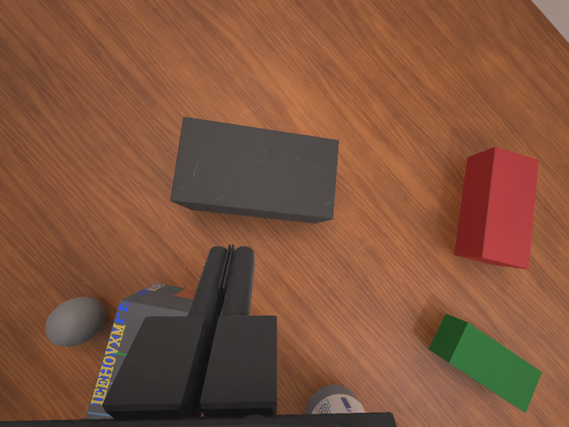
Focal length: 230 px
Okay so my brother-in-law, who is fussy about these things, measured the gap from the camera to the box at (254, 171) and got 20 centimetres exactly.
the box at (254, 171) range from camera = 20 centimetres
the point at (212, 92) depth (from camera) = 26.9 centimetres
